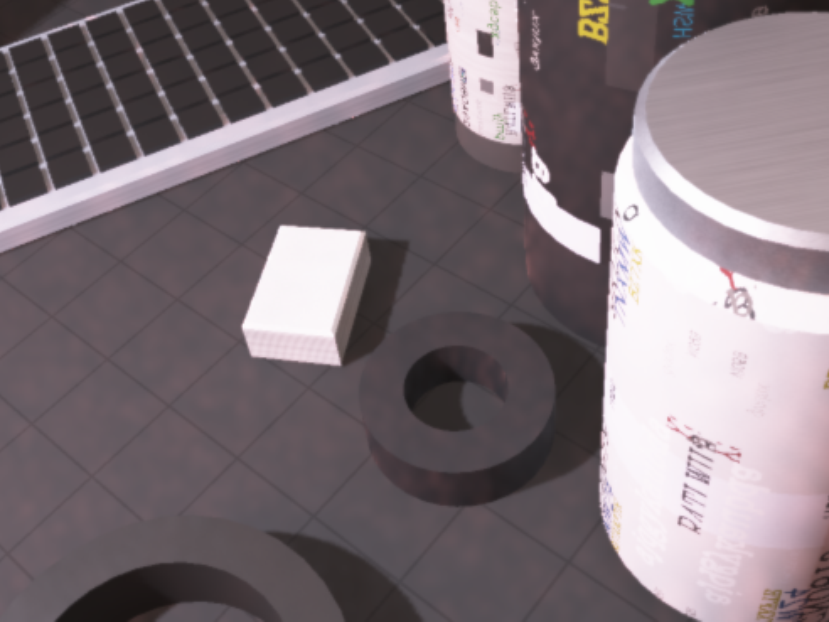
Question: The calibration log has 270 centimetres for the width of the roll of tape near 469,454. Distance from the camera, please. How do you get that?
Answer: 270 centimetres can't be right, so I'll go by the picture.
True size: about 5.8 cm
Opposite edges: (361, 409), (555, 409)
Apparent size = 555 - 361 = 194 px
Focal length: about 1060 px
Distance = focal length * true size / apparent size = 1060 * 5.8 / 194 = 31.7 cm
